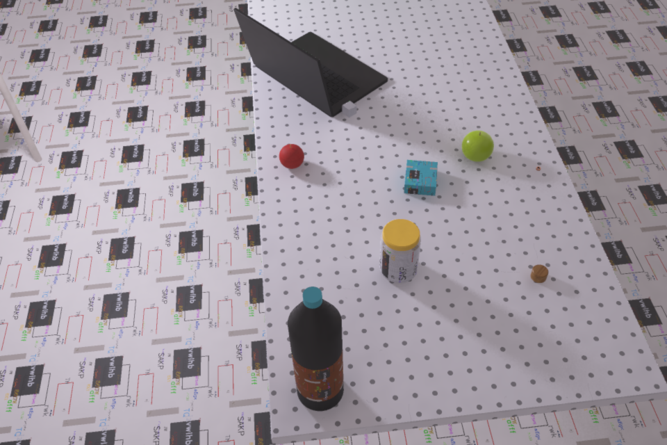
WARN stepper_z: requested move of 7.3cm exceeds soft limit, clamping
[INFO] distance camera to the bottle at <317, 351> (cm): 109.1
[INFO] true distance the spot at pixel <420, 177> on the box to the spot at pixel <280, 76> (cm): 51.6
